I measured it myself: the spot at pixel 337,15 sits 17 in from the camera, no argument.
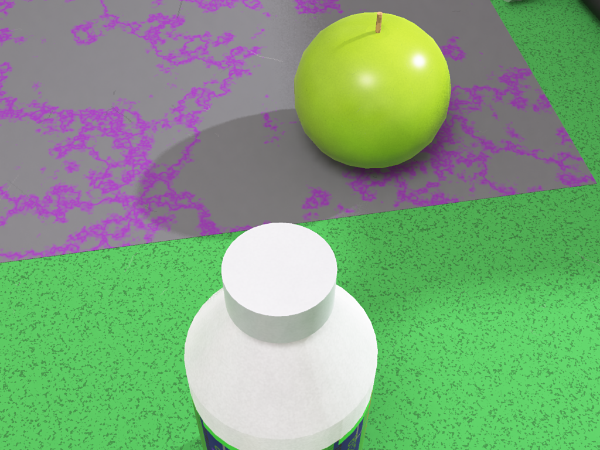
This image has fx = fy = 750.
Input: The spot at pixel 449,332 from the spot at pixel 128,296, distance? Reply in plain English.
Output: I get 5.2 in.
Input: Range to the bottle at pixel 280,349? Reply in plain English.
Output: That's 6.9 in.
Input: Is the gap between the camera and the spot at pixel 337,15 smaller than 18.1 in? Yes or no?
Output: Yes.
